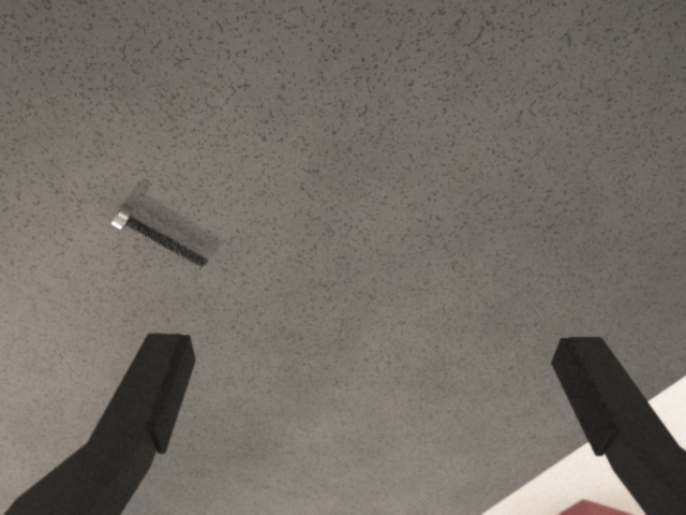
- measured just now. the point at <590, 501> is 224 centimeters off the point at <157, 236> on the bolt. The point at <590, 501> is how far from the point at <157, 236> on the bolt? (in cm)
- 224 centimeters.
